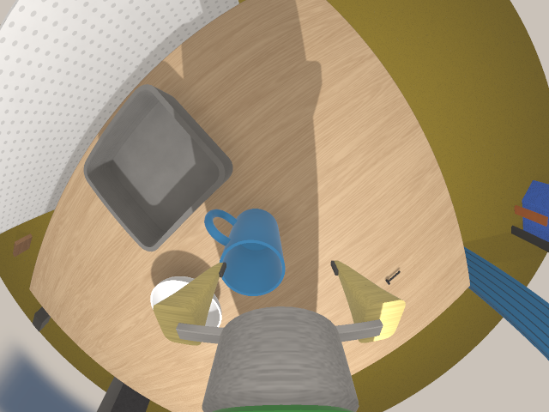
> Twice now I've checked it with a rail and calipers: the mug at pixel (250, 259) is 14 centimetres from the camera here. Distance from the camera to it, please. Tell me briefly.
In camera coordinates, the mug at pixel (250, 259) has a depth of 14 centimetres.
